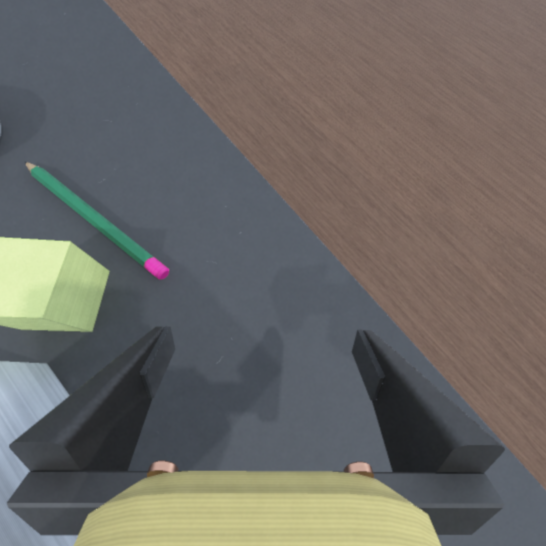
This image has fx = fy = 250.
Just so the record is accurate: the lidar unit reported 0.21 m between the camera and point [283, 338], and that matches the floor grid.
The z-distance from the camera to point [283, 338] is 0.21 m.
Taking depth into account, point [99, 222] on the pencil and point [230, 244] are 0.12 m apart.
